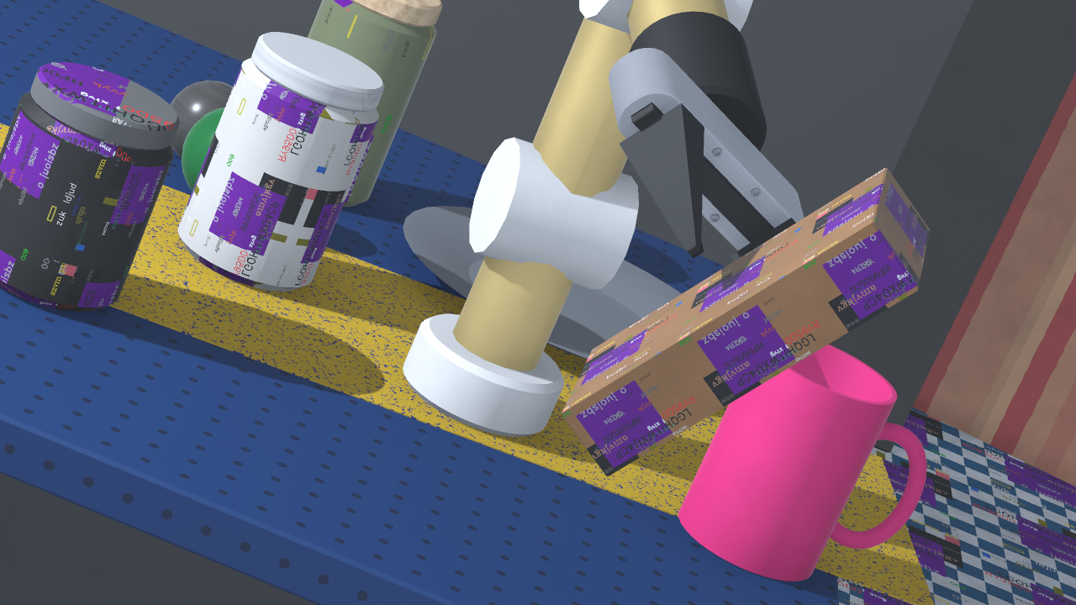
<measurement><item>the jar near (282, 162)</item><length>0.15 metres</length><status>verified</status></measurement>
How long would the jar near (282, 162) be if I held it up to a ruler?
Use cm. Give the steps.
Real size ~ 15.0 cm (your figure)
There's nothing to calculate: the length is 15.0 cm.
